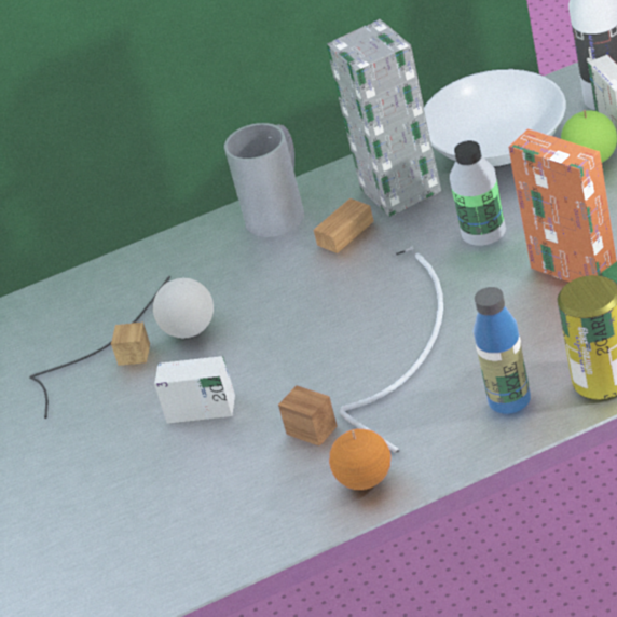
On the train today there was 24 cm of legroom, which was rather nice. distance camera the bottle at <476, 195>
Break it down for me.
Real size ≈ 12.7 cm
Opposite edges: (465, 140), (486, 244)
Apparent size = √((486 - 465)² + (244 - 140)²) = 106 px
Focal length ≈ 2460 px
Depth = focal length × real size / apparent size = 2460 × 12.7 / 106 = 294.7 cm
